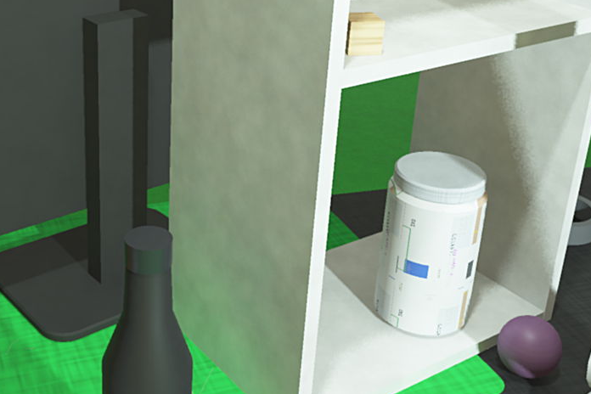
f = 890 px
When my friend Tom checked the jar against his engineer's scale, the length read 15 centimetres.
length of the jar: 15 centimetres
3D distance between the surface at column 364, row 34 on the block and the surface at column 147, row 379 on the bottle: 24 centimetres
